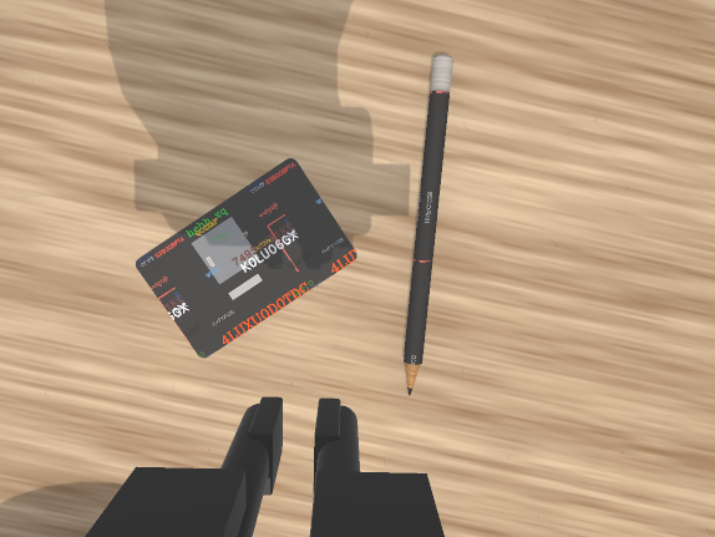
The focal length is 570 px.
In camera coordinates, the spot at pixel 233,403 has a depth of 26.3 centimeters.
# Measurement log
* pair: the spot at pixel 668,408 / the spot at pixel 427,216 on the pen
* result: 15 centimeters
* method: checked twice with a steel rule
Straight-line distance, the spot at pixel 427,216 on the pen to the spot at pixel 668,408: 15 centimeters.
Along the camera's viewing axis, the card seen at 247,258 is 26 centimeters out.
